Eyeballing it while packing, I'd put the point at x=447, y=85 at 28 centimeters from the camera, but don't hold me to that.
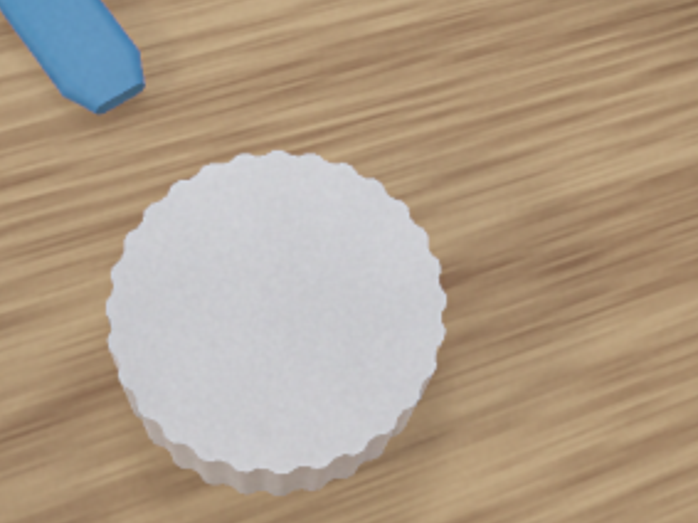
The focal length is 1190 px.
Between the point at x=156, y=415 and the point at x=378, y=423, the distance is 3.1 centimeters.
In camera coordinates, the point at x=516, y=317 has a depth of 19.8 centimeters.
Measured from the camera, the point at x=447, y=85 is 21.2 centimeters away.
